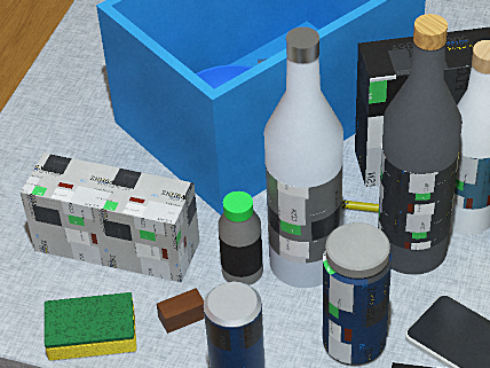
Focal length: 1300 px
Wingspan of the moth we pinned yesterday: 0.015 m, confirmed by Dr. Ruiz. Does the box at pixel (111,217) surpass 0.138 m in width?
No

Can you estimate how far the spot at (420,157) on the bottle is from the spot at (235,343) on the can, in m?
0.253 m

